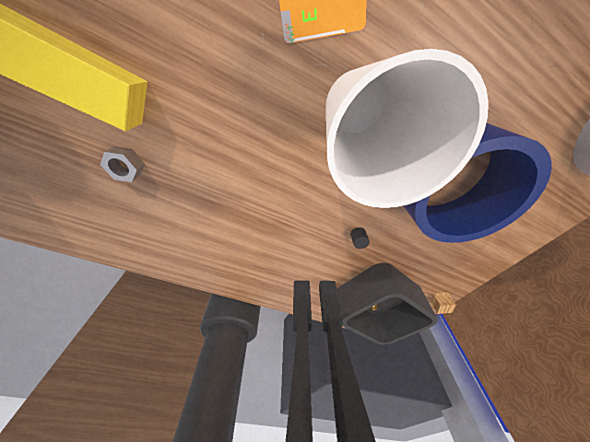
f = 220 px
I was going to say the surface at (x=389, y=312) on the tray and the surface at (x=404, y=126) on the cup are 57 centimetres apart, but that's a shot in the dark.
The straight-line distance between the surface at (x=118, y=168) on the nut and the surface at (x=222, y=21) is 15 centimetres.
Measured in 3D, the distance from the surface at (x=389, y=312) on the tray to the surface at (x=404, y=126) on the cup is 29 centimetres.
